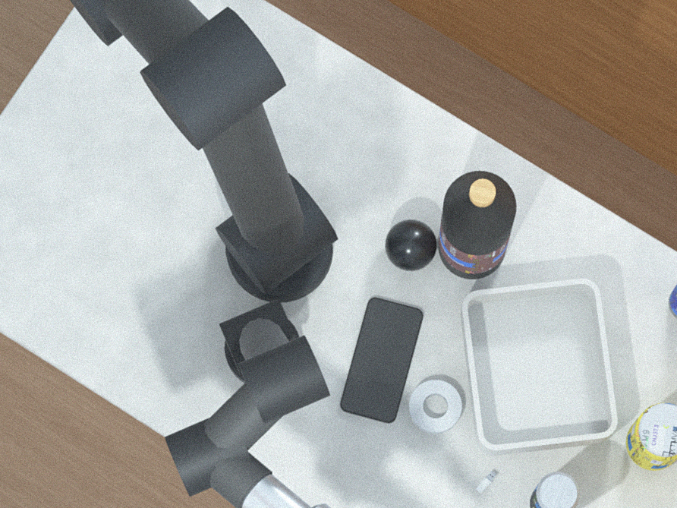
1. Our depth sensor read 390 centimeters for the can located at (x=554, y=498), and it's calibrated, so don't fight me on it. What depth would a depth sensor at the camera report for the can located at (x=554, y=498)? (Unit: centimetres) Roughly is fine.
390 centimeters
